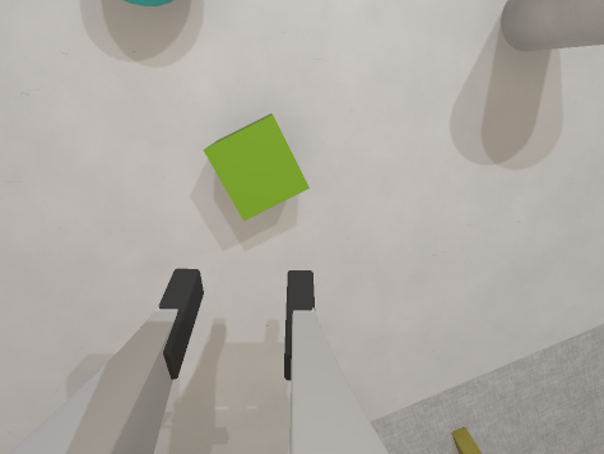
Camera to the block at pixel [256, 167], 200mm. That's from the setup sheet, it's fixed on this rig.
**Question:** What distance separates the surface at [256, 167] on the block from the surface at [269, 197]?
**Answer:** I get 21mm.

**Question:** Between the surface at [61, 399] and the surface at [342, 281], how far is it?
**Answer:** 271mm

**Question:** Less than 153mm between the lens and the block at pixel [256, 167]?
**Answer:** No

